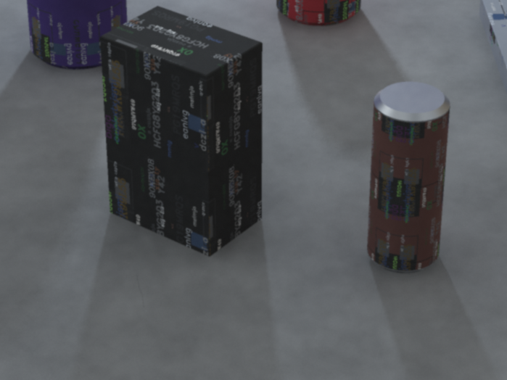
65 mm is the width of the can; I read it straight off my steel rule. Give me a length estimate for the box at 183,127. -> about 213 mm
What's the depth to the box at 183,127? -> about 1415 mm
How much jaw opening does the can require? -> 65 mm
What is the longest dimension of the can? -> about 176 mm
